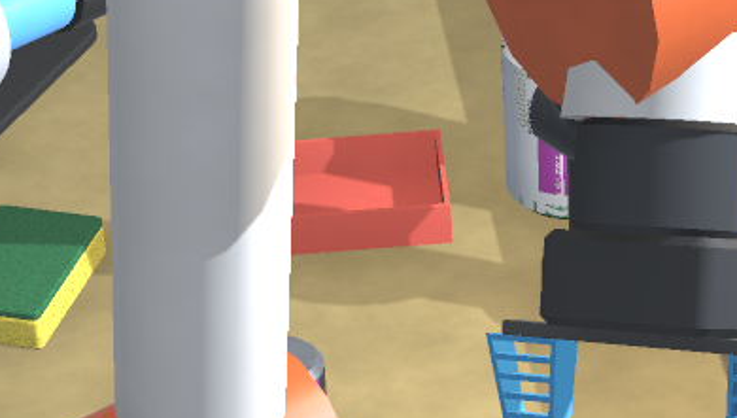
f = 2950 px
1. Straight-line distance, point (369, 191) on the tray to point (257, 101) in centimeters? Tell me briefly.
Looks like 66.6 centimeters.
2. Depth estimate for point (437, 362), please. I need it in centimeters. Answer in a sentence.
I'd estimate 175.2 centimeters.
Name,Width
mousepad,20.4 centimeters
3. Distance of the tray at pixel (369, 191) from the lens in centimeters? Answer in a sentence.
The camera is 190.7 centimeters from the tray at pixel (369, 191).
